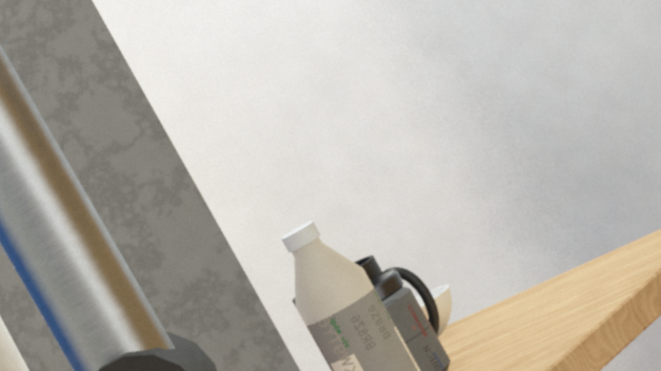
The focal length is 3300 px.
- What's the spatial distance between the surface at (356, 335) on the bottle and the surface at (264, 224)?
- 3 feet
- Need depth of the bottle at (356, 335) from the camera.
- 8.8 feet
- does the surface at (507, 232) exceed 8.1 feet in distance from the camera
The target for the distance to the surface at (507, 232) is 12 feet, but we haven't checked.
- yes
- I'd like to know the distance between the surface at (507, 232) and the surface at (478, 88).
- 0.5 feet
